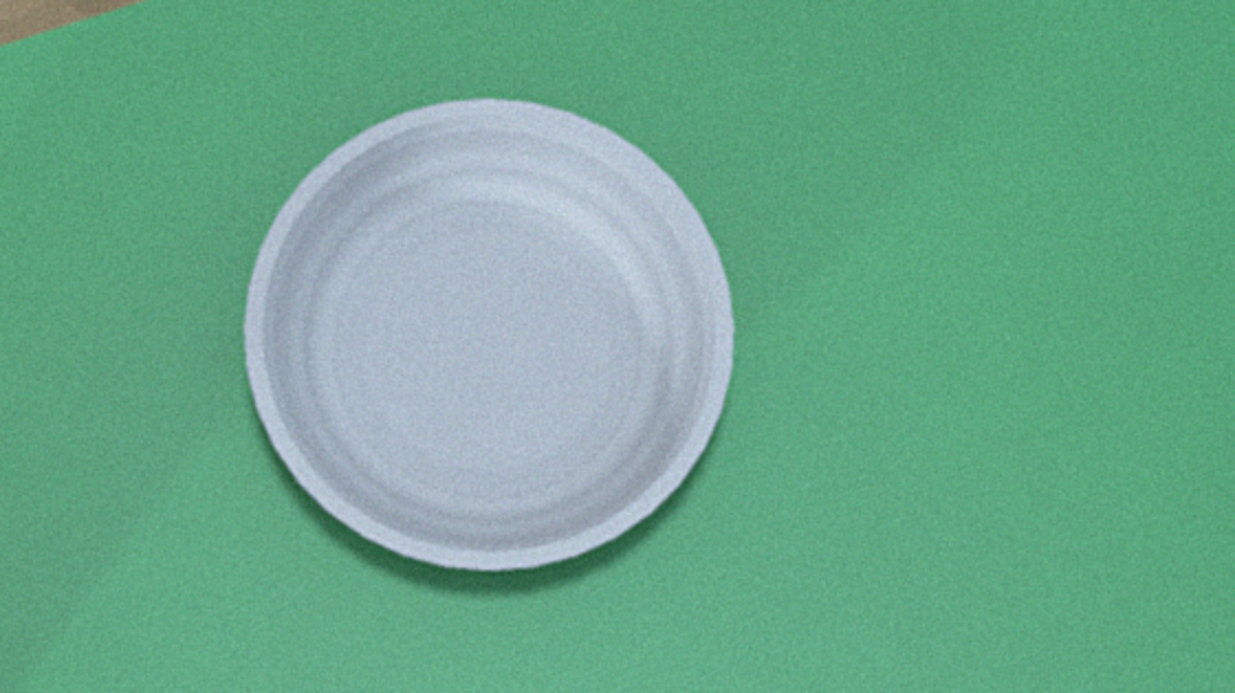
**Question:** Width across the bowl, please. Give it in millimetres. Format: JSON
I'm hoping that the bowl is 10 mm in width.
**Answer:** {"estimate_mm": 82}

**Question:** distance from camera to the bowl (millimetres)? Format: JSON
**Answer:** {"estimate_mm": 548}

